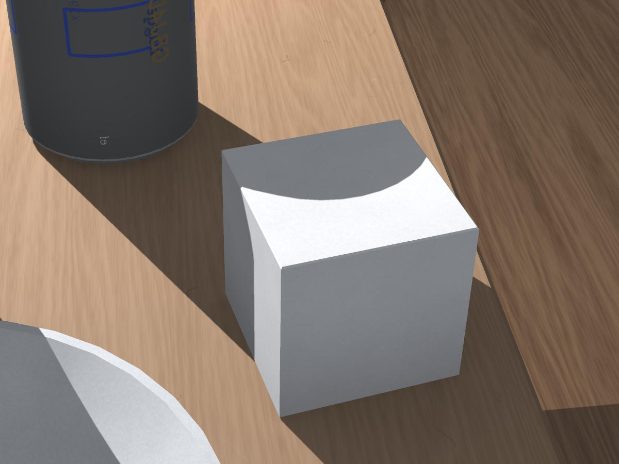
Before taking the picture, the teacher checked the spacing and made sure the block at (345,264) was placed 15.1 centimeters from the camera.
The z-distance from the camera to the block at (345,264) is 15.1 centimeters.
